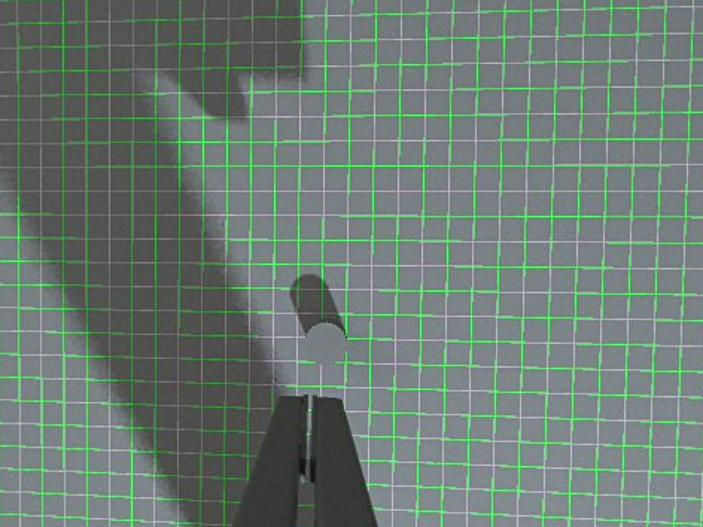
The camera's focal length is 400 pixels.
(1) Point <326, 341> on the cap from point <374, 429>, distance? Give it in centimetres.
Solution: Looks like 6.8 cm.
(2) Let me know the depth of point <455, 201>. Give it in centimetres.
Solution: I'd estimate 23.8 cm.
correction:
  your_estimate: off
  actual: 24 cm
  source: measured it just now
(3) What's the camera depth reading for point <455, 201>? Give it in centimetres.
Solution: No need to estimate: it's 24 cm.
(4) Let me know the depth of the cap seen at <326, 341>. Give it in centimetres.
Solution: That's 20.7 cm.
